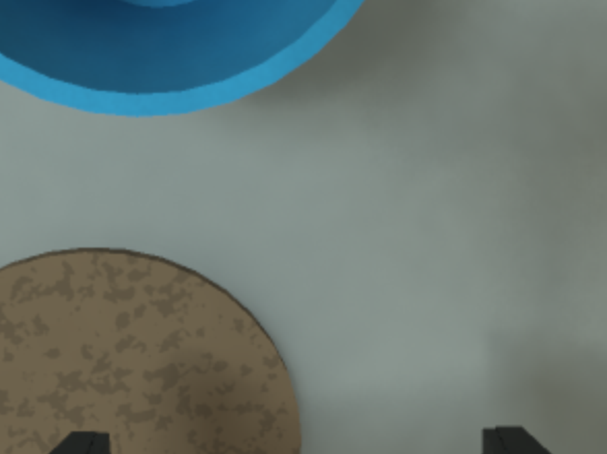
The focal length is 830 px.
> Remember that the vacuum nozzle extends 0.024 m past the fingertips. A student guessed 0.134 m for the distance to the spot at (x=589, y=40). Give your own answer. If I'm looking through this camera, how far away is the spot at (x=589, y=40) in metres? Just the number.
0.197
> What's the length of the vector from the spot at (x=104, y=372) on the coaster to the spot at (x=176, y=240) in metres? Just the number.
0.035
